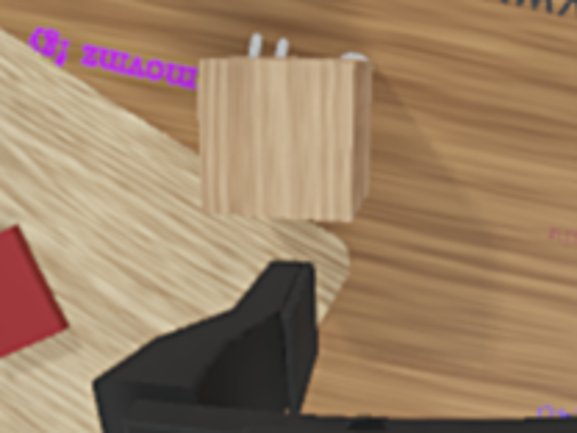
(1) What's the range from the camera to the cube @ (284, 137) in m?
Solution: About 0.223 m.
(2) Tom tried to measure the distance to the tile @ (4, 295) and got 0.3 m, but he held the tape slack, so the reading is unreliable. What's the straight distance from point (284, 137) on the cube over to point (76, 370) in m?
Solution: About 0.169 m.
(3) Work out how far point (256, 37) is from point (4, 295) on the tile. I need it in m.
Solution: About 0.164 m.
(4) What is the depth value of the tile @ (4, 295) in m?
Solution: About 0.314 m.
